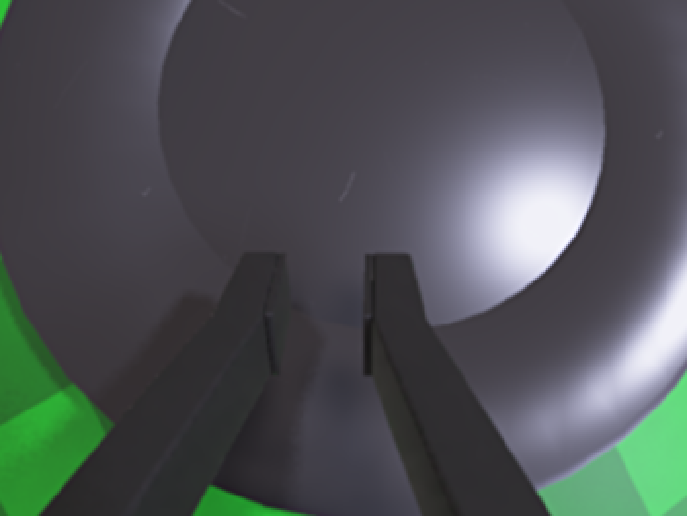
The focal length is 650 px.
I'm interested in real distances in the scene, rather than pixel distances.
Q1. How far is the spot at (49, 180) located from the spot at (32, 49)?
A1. About 1.5 in

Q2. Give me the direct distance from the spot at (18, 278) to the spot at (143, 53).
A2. About 2.8 in

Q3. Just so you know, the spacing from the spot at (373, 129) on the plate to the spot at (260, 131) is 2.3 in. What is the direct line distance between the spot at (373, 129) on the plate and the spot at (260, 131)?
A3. 2.3 in

